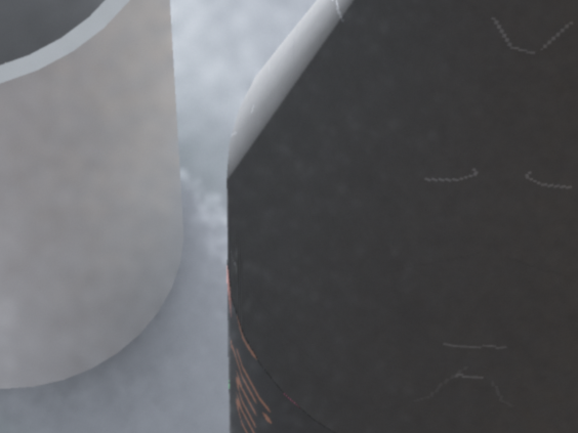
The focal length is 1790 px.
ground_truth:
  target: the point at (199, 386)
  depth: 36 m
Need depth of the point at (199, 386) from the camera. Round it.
Roughly 36 centimeters. The 36 m figure must have the wrong number or unit.
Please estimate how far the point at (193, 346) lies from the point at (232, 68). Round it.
Around 7 centimeters
